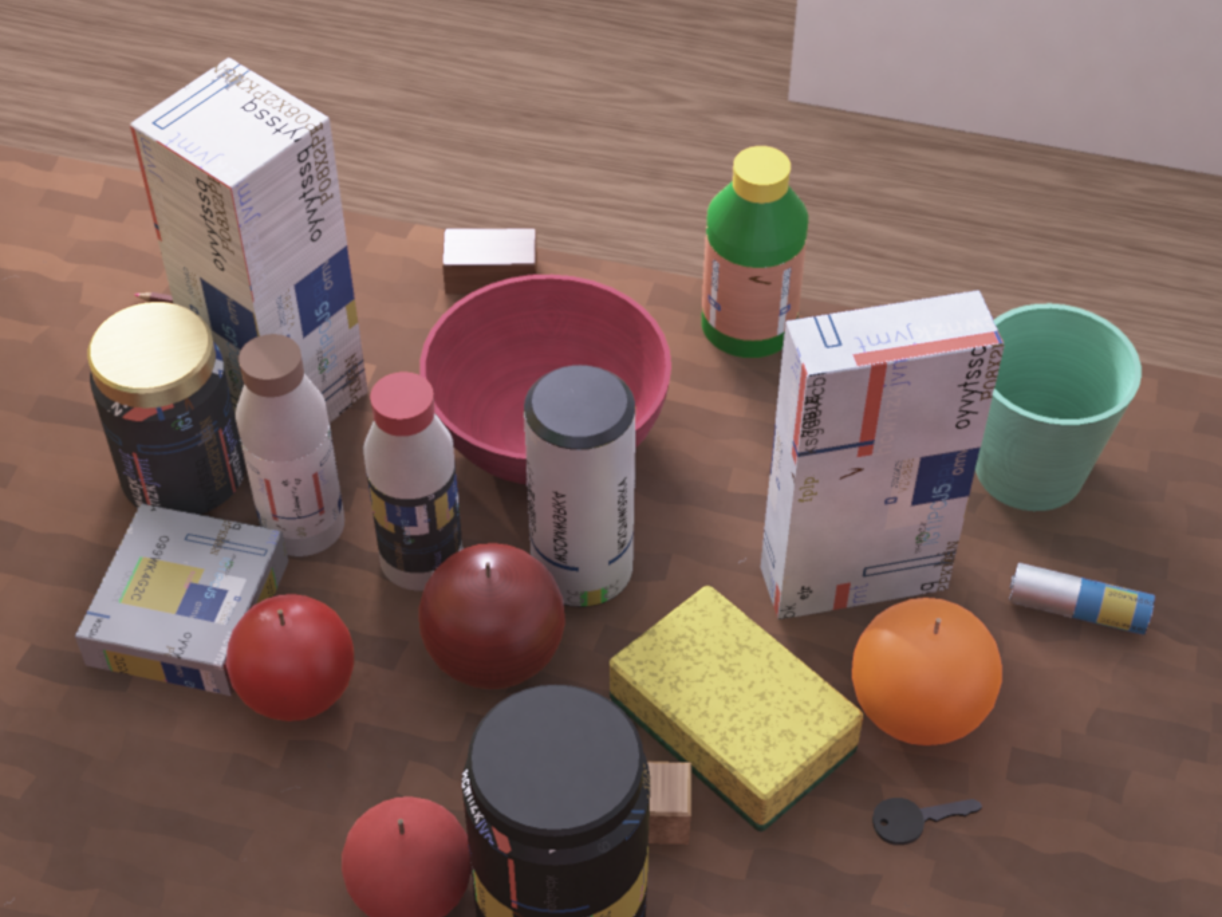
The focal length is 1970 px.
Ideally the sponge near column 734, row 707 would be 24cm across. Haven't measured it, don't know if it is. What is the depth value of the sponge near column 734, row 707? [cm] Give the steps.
Real span ≈ 7.6 cm
Endpoints: (682, 762), (785, 647)
Span in the image = √((785 − 682)² + (762 − 647)²) = 154 px
Depth = focal length × real span ÷ span in the image = 1970 × 7.6 ÷ 154 = 97.2 cm
